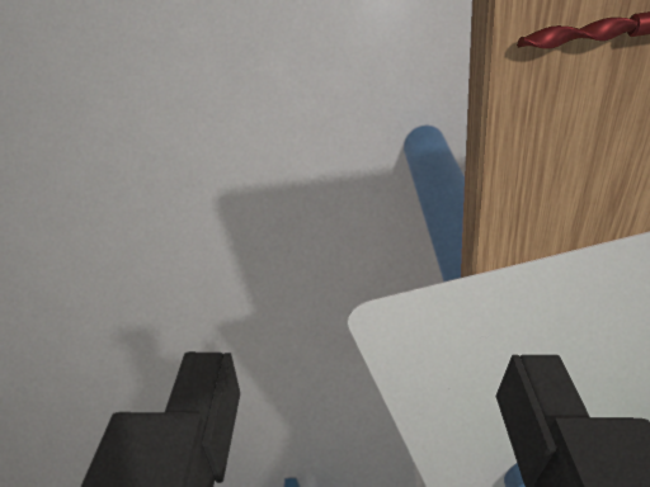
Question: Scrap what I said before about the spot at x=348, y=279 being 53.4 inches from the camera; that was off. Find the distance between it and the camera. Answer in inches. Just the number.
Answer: 47.2

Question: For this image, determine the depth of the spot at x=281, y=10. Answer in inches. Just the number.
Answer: 31.6

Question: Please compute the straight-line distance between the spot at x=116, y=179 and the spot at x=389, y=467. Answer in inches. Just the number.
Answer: 61.2

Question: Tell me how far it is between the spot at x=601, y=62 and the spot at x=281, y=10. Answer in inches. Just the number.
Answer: 29.3

